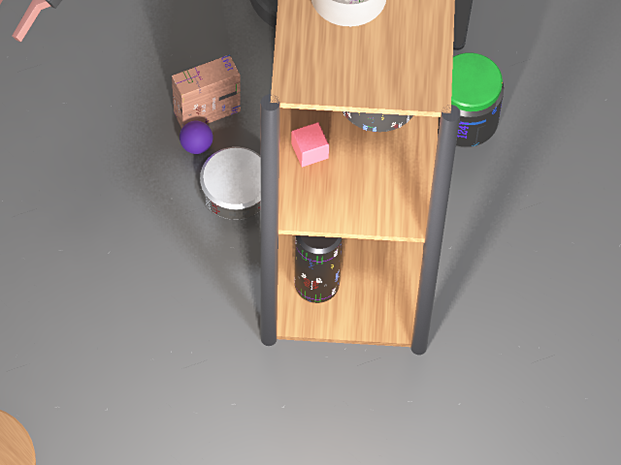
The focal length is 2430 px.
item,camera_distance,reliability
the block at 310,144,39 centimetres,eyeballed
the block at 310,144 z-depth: 260 centimetres
